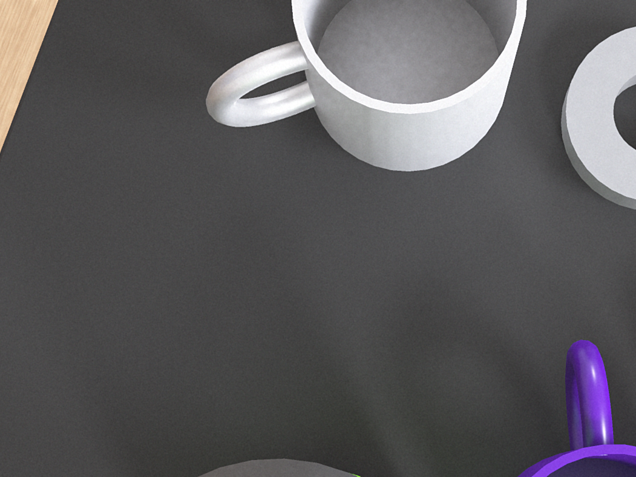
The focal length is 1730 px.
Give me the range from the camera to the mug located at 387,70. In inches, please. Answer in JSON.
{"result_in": 25.7}
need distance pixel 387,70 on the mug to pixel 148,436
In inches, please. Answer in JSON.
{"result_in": 6.4}
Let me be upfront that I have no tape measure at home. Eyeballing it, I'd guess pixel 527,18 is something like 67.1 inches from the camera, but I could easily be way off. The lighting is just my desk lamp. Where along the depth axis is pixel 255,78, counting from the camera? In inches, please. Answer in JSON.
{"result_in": 22.4}
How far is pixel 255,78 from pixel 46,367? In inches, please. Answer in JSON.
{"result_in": 5.9}
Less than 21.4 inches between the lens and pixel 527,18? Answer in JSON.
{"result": false}
